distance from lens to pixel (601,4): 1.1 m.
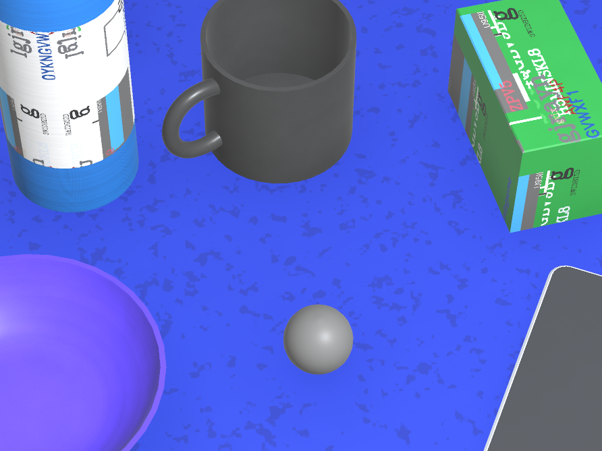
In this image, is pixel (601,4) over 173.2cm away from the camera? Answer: No
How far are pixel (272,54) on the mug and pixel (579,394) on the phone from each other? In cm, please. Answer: Roughly 27.8cm
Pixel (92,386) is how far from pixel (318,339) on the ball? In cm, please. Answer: Roughly 11.9cm
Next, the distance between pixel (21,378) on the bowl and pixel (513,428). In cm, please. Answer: Roughly 25.3cm
